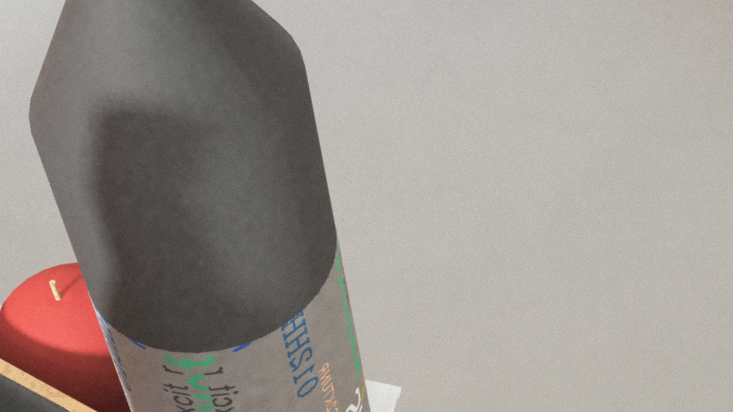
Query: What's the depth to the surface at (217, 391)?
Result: Around 59.3 cm.
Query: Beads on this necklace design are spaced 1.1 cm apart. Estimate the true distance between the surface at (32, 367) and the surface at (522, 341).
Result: Around 85.4 cm.
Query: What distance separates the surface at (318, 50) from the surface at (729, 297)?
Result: Around 51.1 cm.
